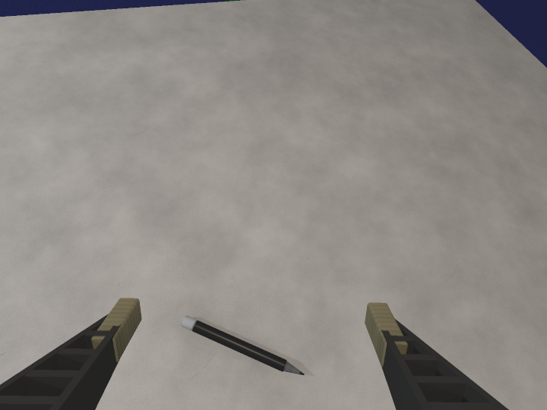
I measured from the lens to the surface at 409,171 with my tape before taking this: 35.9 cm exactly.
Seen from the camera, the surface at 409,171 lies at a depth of 35.9 cm.
